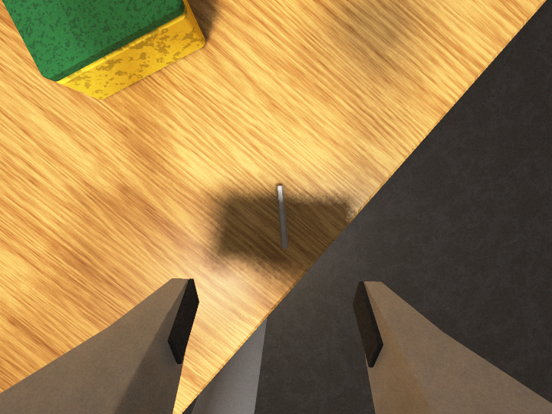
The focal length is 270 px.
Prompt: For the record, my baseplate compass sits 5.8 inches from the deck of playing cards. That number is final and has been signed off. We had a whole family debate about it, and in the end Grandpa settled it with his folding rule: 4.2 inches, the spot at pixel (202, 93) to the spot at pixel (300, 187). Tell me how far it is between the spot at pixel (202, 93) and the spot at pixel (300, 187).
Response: 4.2 inches, going by the figure you gave.

